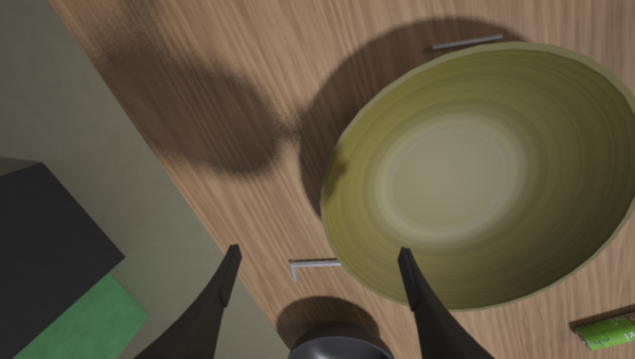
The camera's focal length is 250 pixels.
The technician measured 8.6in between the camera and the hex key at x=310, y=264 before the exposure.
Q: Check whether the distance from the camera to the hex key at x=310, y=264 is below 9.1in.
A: yes
